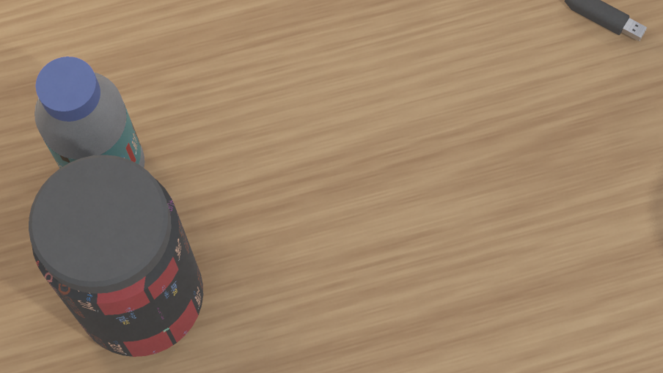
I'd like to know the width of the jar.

about 6.7 centimetres

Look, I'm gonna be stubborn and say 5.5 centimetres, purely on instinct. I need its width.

about 6.7 centimetres

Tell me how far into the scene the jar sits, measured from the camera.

about 62 centimetres

